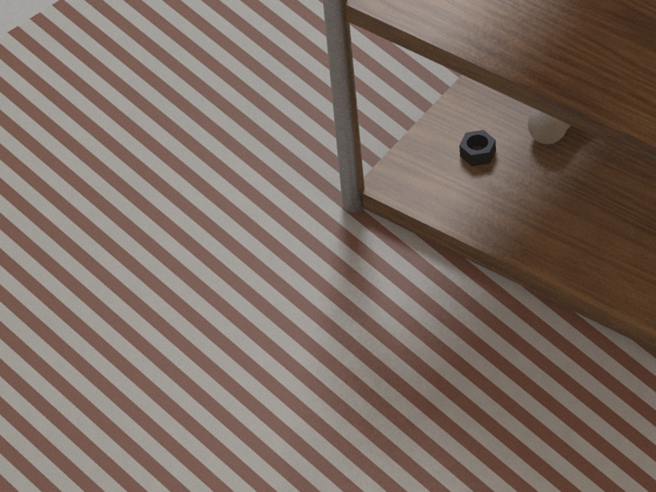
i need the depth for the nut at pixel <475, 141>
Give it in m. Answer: About 2 meters.
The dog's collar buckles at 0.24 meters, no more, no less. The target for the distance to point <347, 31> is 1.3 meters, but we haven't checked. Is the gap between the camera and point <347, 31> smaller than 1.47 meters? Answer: Nope.
